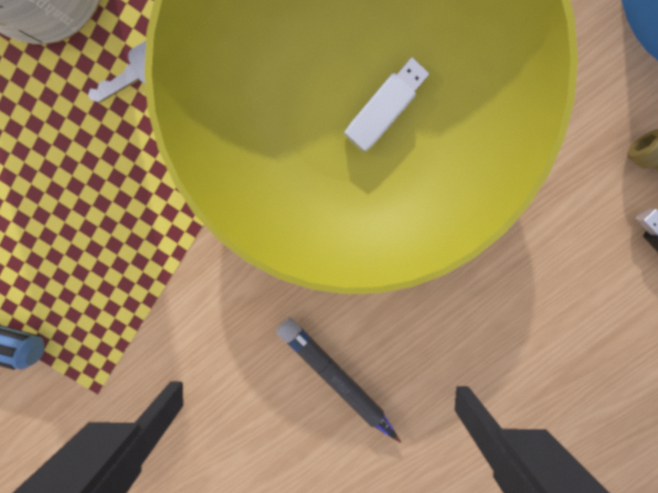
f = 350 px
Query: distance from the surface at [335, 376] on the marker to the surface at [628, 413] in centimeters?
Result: 18.3
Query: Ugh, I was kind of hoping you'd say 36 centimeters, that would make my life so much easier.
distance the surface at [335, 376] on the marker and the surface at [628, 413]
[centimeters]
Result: 18.3
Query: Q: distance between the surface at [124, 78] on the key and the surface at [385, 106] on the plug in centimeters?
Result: 13.7
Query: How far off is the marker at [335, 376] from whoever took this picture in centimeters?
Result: 20
